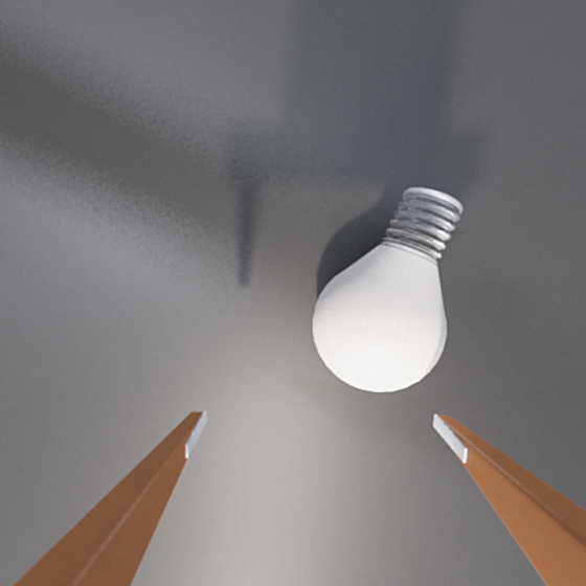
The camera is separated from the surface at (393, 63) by 15 cm.
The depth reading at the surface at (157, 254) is 16 cm.
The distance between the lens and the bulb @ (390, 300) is 11 cm.
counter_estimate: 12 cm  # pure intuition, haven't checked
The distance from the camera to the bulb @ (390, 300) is 11 cm.
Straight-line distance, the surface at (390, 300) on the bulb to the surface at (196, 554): 19 cm.
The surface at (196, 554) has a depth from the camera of 18 cm.
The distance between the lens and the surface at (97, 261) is 16 cm.
